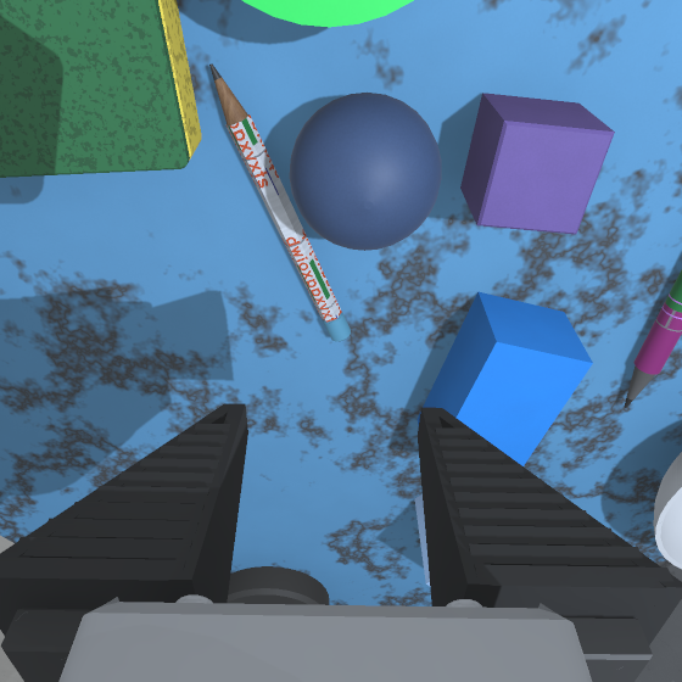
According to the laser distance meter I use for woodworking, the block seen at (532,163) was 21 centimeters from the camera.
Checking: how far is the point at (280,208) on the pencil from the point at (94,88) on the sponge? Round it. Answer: About 8 centimeters.
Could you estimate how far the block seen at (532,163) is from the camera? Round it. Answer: 21 centimeters.
